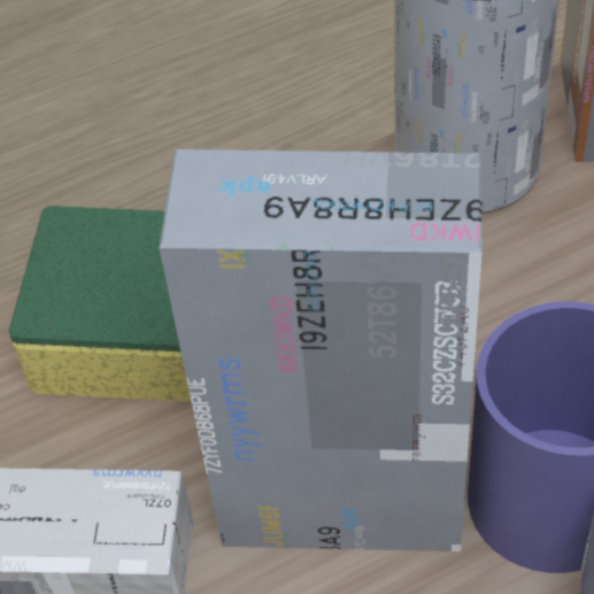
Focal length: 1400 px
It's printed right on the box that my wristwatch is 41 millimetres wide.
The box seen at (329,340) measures 90 millimetres across.
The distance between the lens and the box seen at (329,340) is 425 millimetres.
